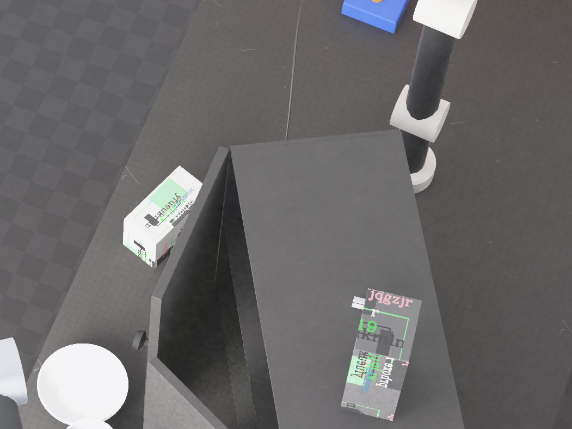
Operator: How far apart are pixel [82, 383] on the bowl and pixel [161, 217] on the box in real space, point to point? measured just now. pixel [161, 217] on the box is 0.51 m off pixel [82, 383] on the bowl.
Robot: 0.51 m
